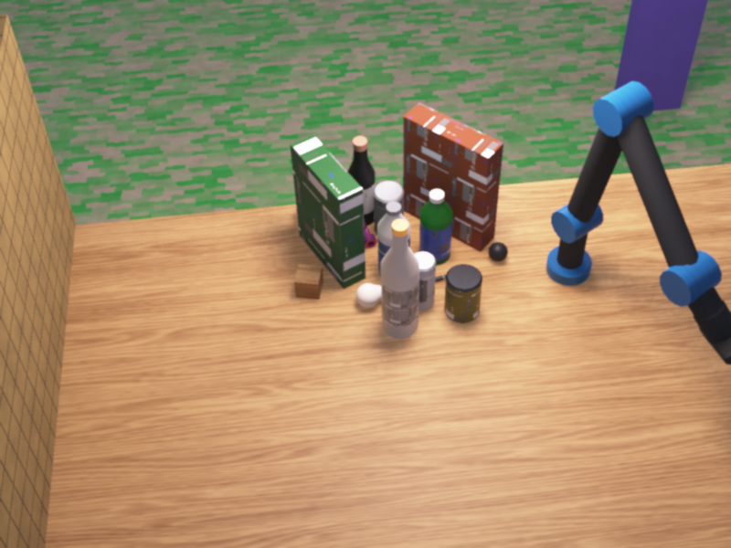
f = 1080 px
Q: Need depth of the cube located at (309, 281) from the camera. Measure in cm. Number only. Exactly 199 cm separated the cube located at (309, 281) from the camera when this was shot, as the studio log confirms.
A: 199
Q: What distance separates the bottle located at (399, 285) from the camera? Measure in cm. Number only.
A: 184
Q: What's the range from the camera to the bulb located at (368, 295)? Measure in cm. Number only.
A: 197
